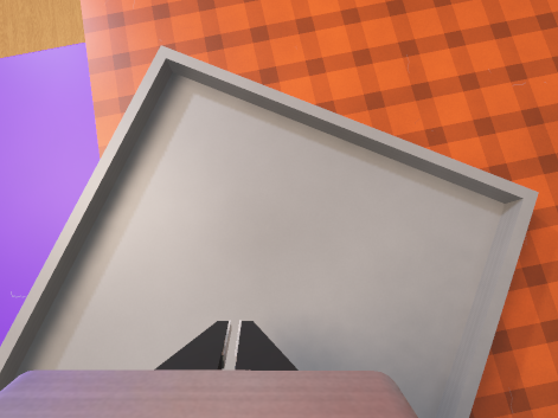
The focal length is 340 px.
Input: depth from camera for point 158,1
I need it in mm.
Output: 186 millimetres.
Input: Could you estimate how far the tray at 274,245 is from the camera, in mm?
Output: 161 millimetres.
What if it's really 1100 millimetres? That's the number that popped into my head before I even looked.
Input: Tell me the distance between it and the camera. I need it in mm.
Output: 161 millimetres.
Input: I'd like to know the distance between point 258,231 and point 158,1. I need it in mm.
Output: 140 millimetres.
